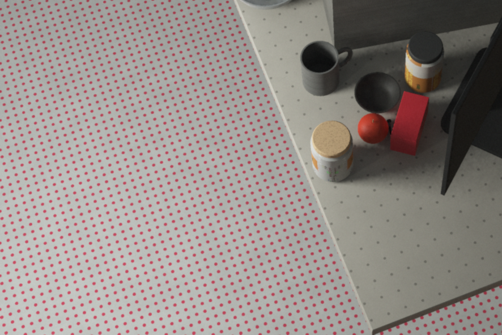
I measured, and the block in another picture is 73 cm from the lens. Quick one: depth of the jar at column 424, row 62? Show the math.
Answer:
True size ≈ 7.3 cm
Opposite edges: (406, 60), (442, 63)
Size in the image = √((442 - 406)² + (63 - 60)²) = 36 px
Focal length ≈ 1220 px
Distance from the camera = focal length × true size / size in the image = 1220 × 7.3 / 36 = 247.4 cm
